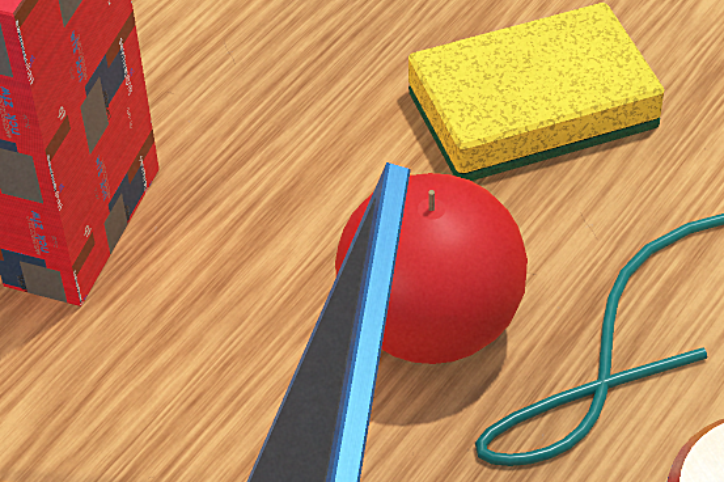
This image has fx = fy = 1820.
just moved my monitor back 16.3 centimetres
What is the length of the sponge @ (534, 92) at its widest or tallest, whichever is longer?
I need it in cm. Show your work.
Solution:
Distance ≈ 88.2 cm
Edge pixels: (425, 121), (643, 59)
Span in pixels = sqrt((643 - 425)^2 + (121 - 59)^2) = 227 px
True span = distance * span in pixels / focal length = 88.2 * 227 / 1820 = 11.0 cm
